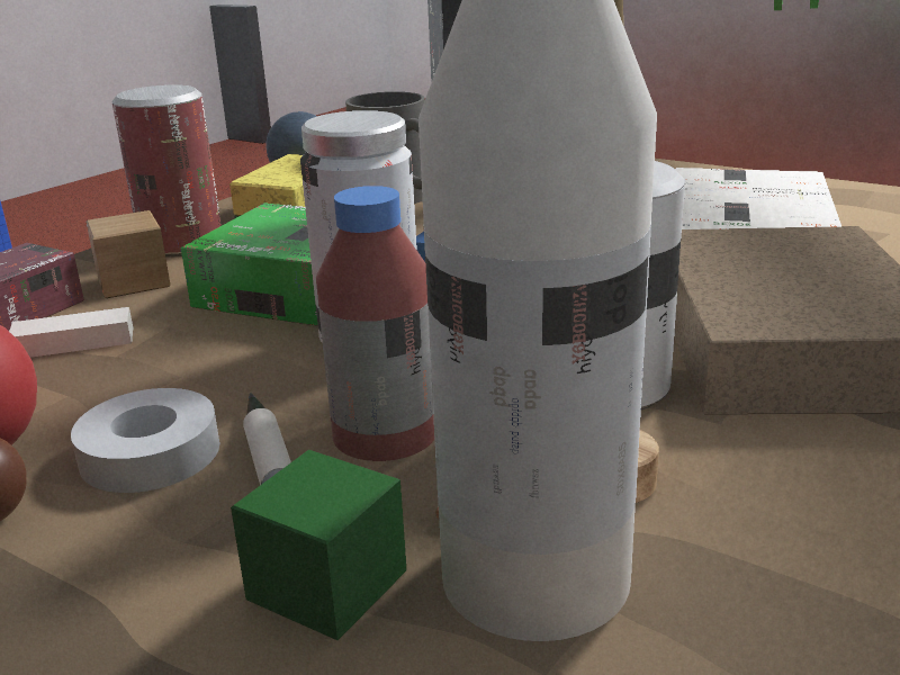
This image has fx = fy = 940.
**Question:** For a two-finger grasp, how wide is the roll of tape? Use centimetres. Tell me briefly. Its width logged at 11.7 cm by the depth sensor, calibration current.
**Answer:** 11.7 cm, as you mentioned.

